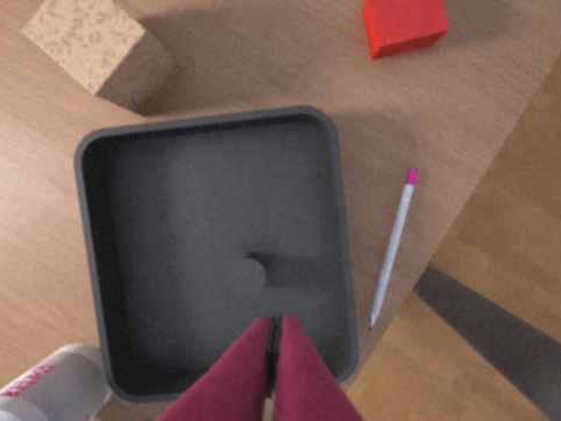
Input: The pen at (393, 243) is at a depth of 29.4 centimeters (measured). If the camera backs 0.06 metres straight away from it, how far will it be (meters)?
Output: 0.354 metres.
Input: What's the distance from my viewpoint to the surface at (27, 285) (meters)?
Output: About 0.32 metres.
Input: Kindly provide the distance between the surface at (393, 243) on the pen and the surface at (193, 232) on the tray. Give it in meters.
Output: About 0.168 metres.
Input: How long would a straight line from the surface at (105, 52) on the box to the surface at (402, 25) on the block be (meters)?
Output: About 0.205 metres.
